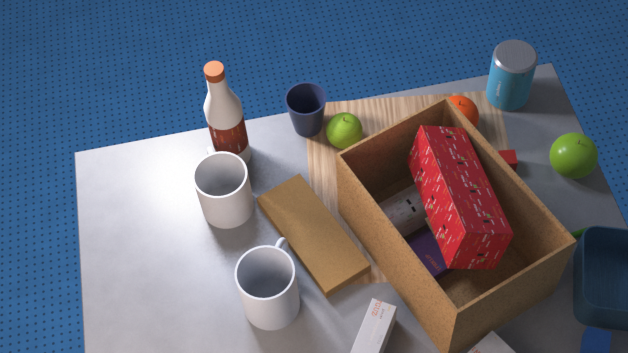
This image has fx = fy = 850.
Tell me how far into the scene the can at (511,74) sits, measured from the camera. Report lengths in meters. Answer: 1.4 m.
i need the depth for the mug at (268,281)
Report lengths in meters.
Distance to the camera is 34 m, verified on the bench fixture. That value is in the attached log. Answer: Roughly 1.32 m. The 34 m figure must have the wrong number or unit.
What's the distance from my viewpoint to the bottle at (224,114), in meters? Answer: Estimated at 1.32 m.
